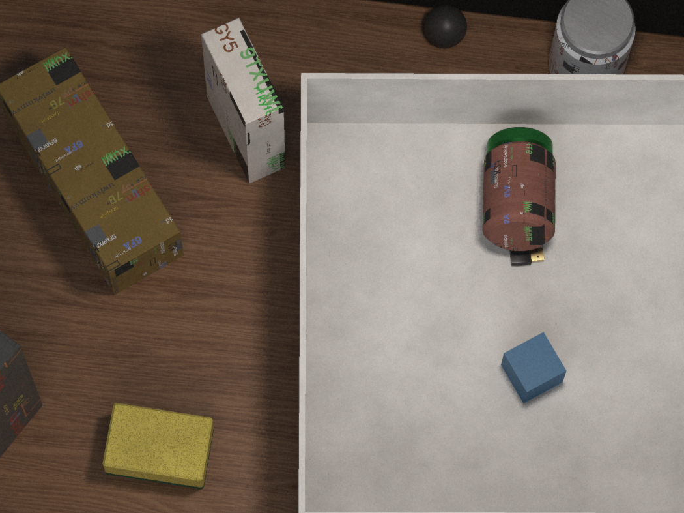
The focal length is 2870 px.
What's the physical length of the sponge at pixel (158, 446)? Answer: Around 0.09 meters
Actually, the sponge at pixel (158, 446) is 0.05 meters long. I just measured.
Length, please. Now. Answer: 0.05 meters
